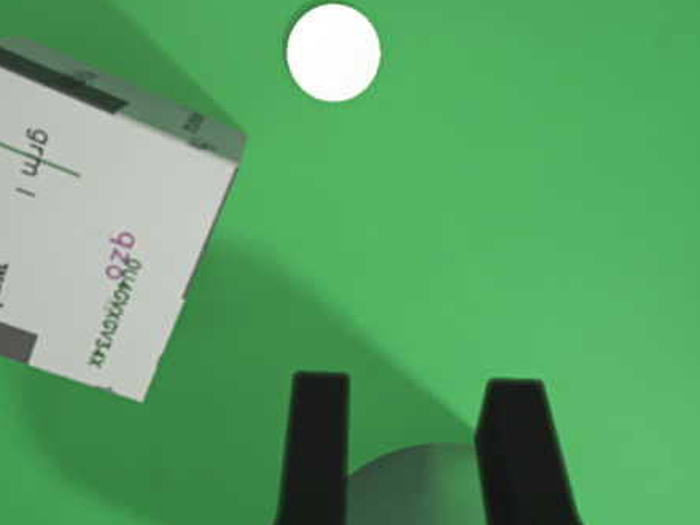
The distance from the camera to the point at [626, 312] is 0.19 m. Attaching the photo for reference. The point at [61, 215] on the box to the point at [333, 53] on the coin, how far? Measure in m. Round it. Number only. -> 0.07
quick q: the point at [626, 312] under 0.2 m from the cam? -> Yes.
